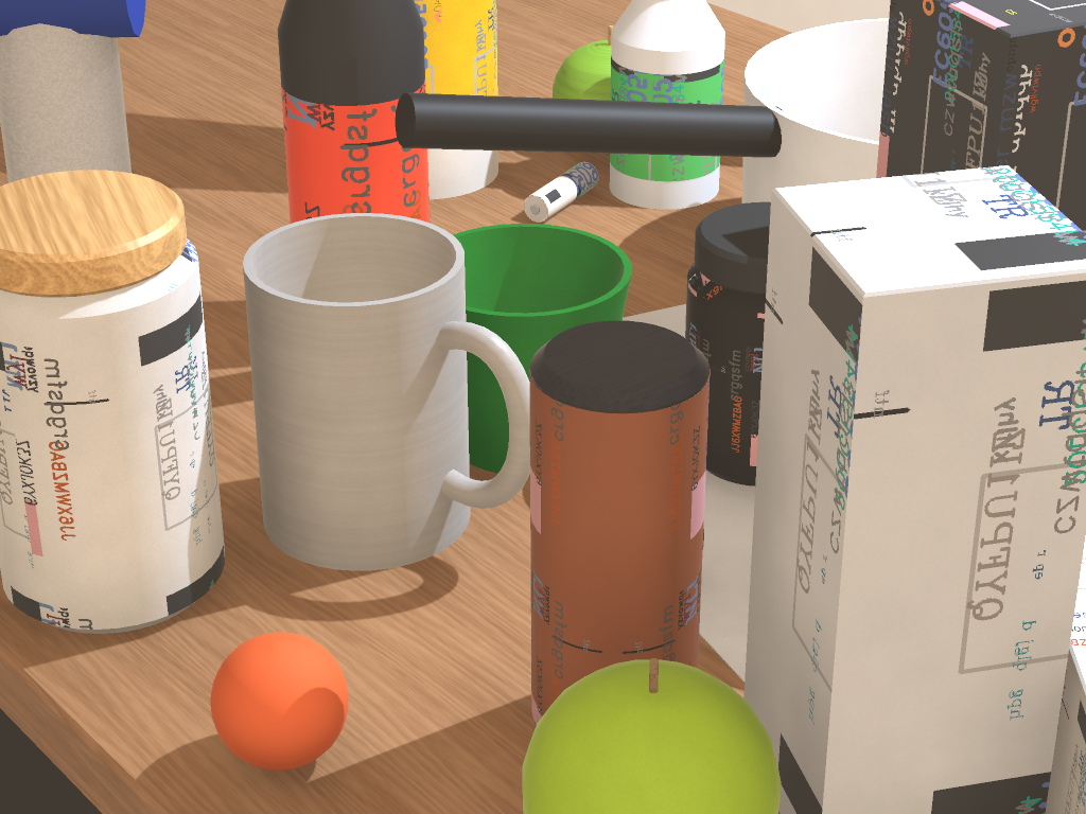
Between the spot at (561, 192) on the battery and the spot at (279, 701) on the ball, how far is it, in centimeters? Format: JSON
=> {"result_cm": 45.1}
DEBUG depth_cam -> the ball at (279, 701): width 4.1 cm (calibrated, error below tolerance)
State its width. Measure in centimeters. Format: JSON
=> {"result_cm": 4.1}
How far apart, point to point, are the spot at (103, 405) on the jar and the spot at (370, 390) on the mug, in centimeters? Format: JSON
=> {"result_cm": 9.4}
